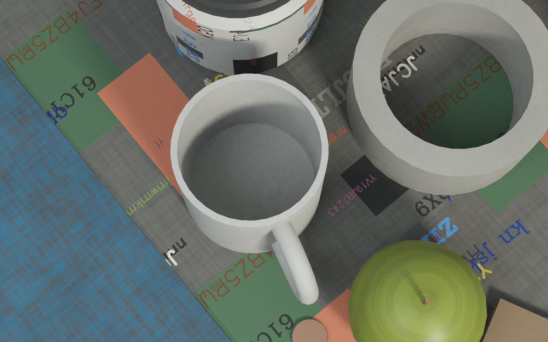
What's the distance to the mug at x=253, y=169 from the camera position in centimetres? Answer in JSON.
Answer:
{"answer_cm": 59.7}
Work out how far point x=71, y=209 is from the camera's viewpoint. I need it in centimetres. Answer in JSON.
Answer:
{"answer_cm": 131.9}
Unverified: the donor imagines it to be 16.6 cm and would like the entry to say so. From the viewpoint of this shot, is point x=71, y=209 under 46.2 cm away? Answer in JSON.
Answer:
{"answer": false}
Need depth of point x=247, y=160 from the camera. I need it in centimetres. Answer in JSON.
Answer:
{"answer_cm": 59.8}
